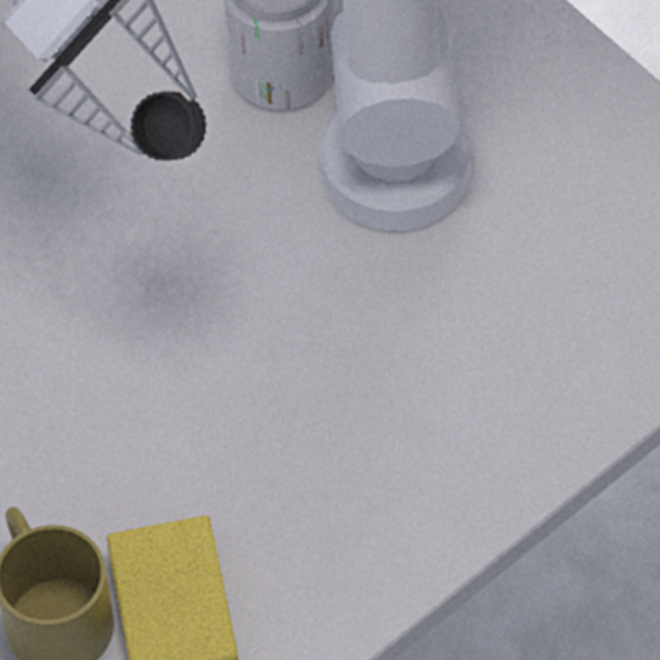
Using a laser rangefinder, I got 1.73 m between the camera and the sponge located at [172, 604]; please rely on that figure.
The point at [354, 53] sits 1.77 m from the camera.
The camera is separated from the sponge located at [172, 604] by 1.73 m.
